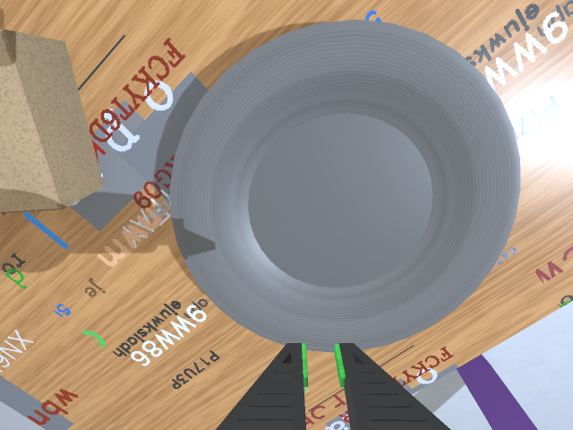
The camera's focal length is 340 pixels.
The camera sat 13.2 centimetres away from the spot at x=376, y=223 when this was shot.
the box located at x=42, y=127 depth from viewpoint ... 9.9 centimetres.
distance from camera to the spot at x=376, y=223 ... 13.2 centimetres.
